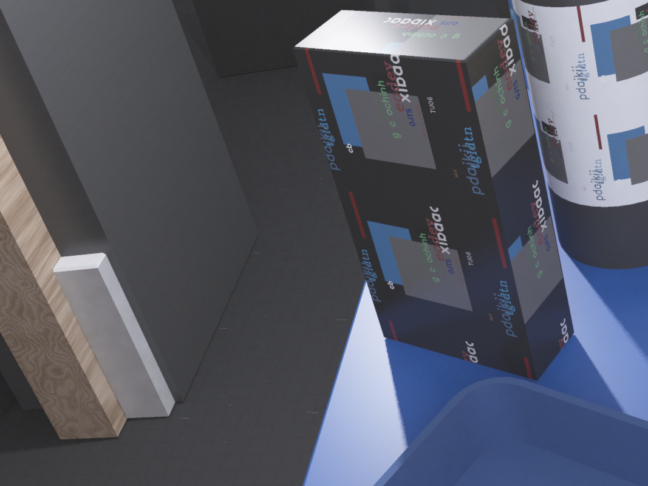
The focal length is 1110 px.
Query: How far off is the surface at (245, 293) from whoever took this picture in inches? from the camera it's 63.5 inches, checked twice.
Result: 63.5
